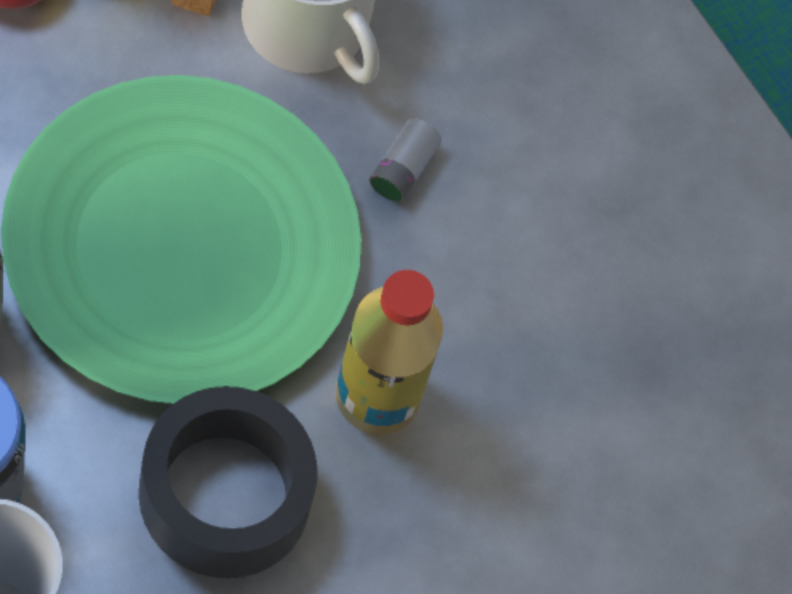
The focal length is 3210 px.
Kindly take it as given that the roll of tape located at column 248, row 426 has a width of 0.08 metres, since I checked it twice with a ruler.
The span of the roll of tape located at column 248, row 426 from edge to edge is 0.08 metres.
